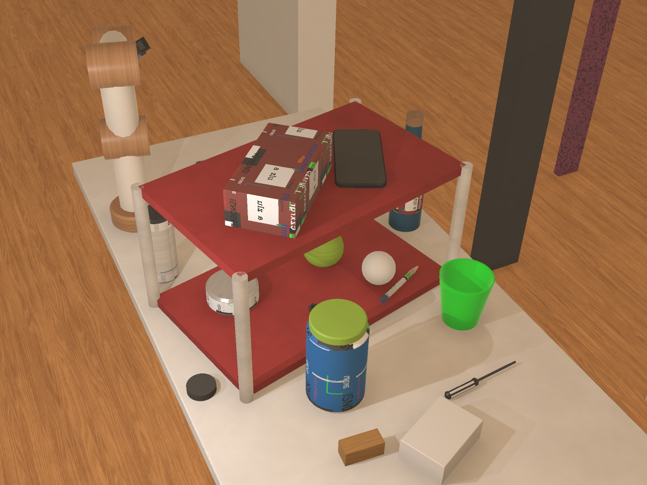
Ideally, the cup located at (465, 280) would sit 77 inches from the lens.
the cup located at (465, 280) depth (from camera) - 52.1 inches
